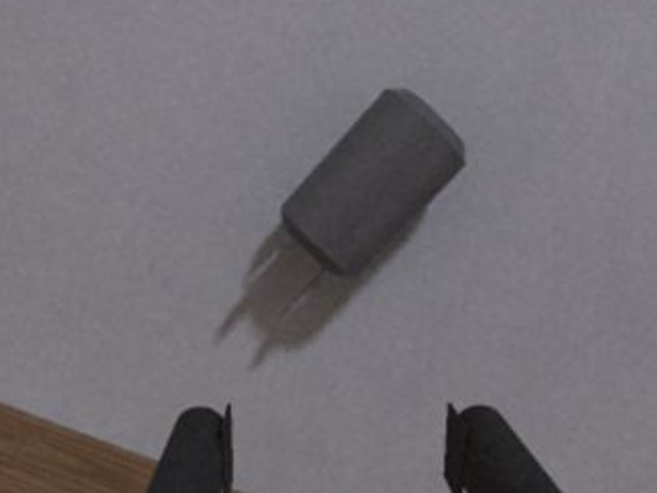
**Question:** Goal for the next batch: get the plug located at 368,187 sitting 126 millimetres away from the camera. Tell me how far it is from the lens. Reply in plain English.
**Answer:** The plug located at 368,187 has a depth from the camera of 161 millimetres.

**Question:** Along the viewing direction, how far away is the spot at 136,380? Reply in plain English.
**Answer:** The spot at 136,380 is at a depth of 193 millimetres.

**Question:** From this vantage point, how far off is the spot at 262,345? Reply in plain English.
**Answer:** The depth of the spot at 262,345 is 193 millimetres.

